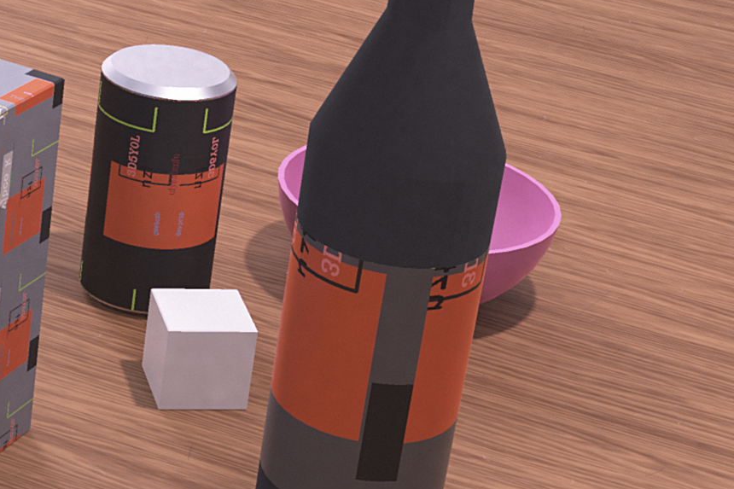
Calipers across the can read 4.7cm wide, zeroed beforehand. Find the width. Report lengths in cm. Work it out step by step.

Actual size ≈ 4.7 cm (as stated)
So the width is 4.7 cm.
